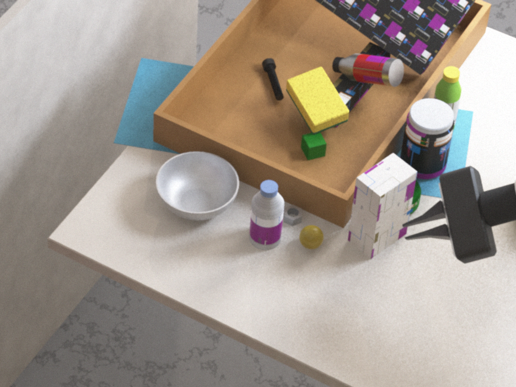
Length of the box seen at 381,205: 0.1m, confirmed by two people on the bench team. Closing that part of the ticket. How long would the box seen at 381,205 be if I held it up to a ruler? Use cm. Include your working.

Physical span ~ 10.0 cm (given)
No estimate is needed, so the answer is 10.0 cm.
